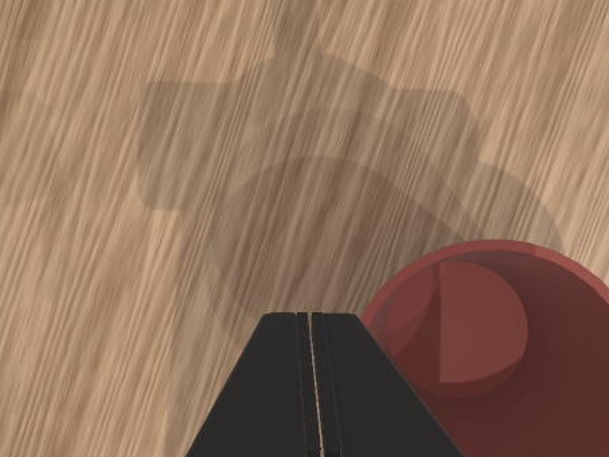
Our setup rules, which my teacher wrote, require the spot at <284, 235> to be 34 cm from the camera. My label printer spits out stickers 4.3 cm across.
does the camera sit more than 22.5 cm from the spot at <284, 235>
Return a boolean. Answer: true
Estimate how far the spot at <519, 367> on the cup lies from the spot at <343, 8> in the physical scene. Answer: Between the spot at <519, 367> on the cup and the spot at <343, 8>, the distance is 15.2 cm.
